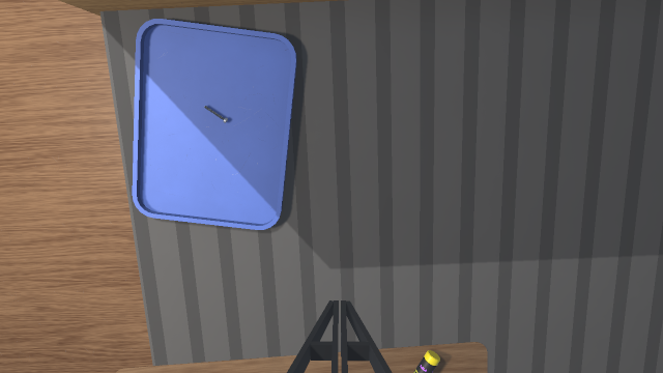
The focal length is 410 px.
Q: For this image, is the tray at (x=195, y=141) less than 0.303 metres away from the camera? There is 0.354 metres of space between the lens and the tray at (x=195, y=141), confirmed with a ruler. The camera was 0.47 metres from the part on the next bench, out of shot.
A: Nope.
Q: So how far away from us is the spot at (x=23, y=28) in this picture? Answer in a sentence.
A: The camera is 0.839 metres from the spot at (x=23, y=28).
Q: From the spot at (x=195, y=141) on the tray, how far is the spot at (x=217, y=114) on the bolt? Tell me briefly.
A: 0.032 metres
